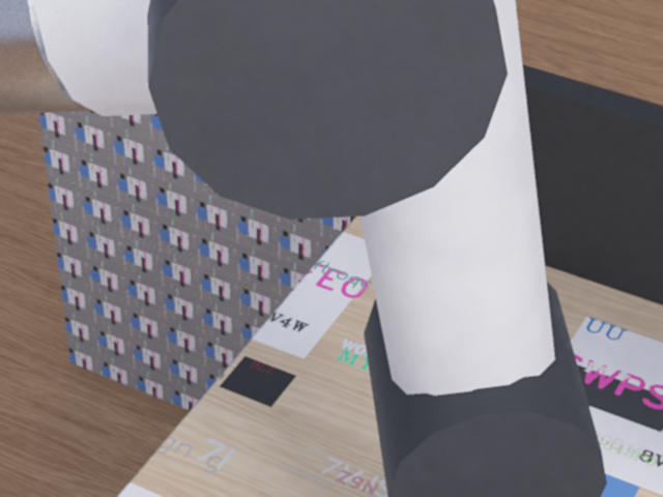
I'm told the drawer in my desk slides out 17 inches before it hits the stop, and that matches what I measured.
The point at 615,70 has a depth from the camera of 105 inches.
